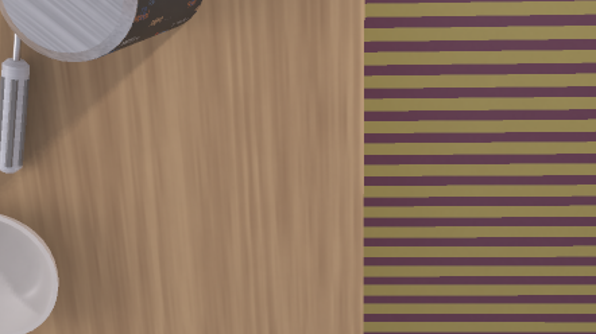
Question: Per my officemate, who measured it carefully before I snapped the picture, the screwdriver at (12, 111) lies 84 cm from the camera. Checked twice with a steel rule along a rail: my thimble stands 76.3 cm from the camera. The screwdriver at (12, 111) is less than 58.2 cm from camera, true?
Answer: No.

